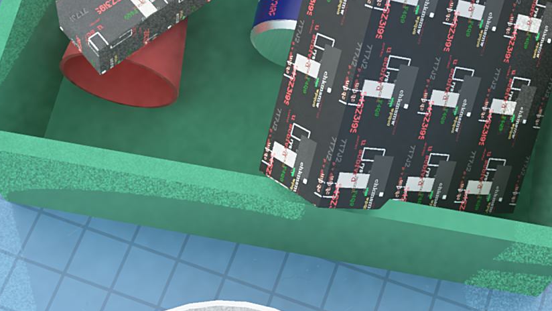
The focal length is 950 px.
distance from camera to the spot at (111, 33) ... 0.627 meters
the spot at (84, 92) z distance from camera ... 0.759 meters
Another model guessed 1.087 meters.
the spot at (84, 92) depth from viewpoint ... 0.759 meters
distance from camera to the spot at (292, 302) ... 0.694 meters
